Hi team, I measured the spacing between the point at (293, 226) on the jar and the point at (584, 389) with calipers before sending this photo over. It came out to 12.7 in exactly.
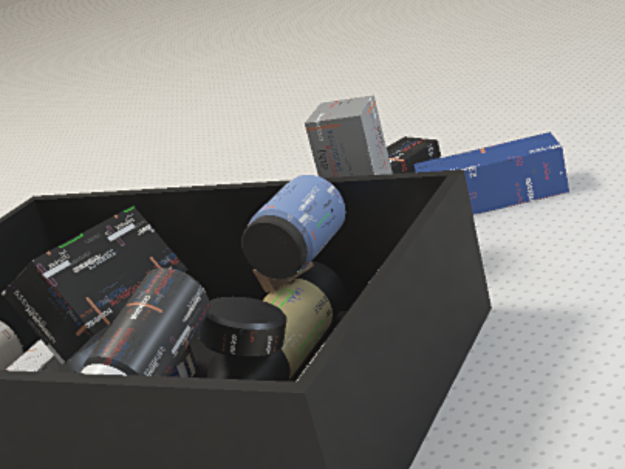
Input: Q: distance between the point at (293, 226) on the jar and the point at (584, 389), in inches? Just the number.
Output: 12.7
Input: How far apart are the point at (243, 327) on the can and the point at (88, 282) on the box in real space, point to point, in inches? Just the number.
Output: 6.5
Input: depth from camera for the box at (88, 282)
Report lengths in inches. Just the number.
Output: 39.1
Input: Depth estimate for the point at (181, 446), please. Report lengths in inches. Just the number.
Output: 32
